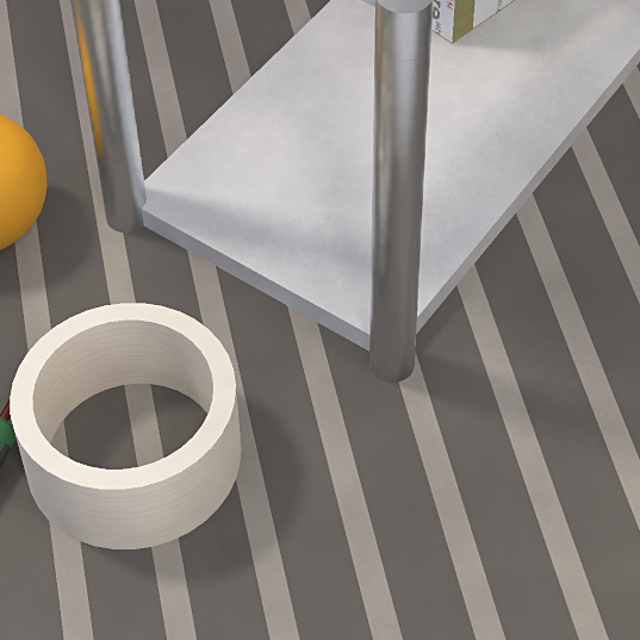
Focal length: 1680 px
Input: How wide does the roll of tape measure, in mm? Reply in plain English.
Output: The roll of tape has a width of 91 millimeters.
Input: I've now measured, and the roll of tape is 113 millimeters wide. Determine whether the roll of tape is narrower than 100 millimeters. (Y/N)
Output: N
